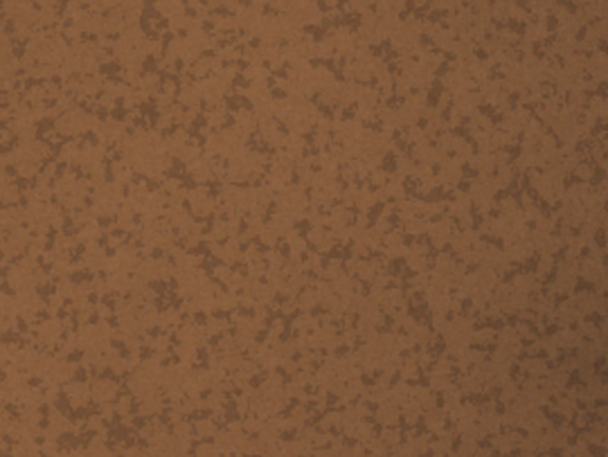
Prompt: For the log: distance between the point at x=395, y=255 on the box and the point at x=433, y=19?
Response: Estimated: 1.3 in.

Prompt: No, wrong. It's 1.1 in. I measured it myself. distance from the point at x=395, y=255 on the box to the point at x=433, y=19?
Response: I get 1.1 in.

